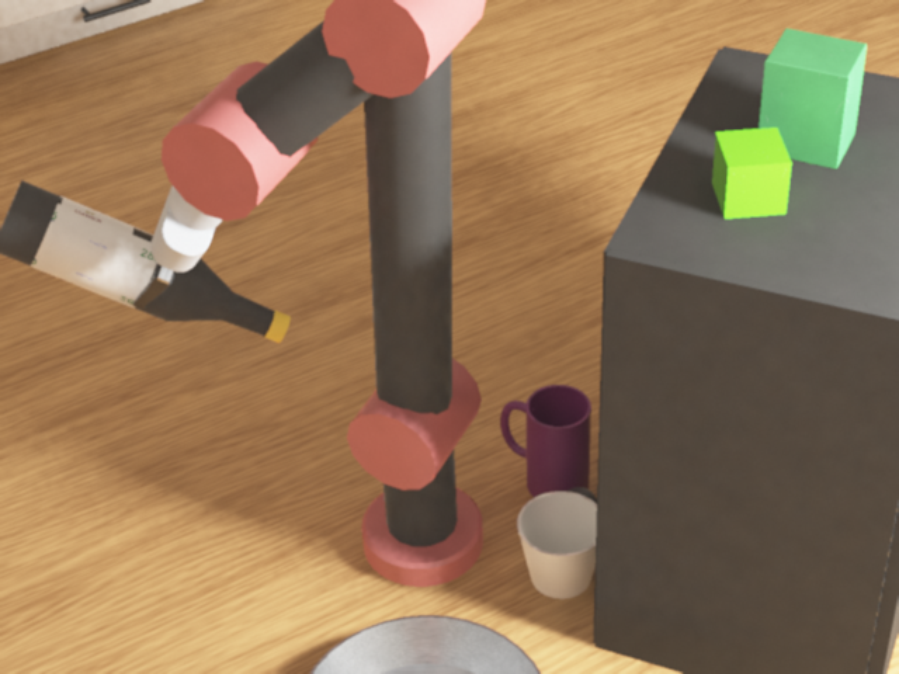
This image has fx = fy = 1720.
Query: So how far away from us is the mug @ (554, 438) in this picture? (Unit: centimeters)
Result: I'd say 178 centimetres.
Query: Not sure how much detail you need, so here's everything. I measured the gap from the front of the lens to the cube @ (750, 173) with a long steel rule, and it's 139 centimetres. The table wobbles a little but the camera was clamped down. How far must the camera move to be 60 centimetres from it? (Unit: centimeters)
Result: Going by the figure you gave, it's 79 centimetres.
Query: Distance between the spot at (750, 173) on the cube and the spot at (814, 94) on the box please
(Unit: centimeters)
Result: Straight line: 10 centimetres.
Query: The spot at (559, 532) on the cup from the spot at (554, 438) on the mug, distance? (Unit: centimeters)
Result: I get 10 centimetres.
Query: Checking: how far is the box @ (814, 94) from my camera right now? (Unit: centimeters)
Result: 143 centimetres.
